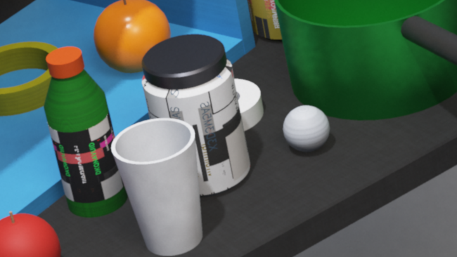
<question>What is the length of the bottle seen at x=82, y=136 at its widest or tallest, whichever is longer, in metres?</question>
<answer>about 0.15 m</answer>
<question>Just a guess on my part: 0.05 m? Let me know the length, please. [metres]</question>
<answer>about 0.15 m</answer>
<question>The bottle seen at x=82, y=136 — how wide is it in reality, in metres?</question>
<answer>about 0.05 m</answer>
